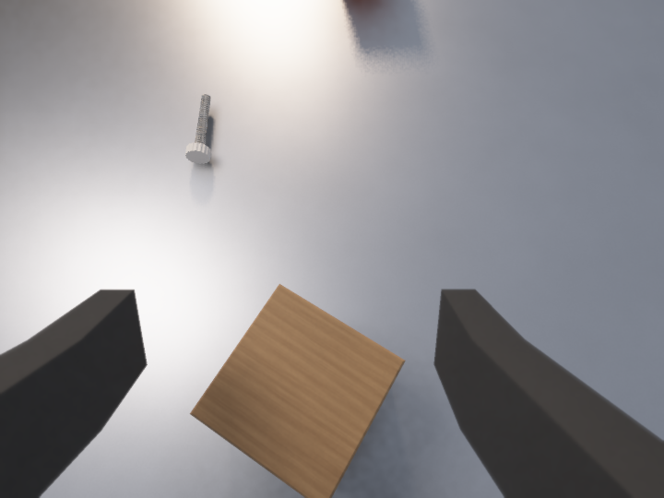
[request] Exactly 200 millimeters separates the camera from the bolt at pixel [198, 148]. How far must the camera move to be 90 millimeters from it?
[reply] 110 millimeters.
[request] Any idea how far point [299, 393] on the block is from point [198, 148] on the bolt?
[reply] 131 millimeters.
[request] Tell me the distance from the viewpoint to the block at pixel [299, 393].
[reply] 124 millimeters.
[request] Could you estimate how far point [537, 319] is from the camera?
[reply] 179 millimeters.
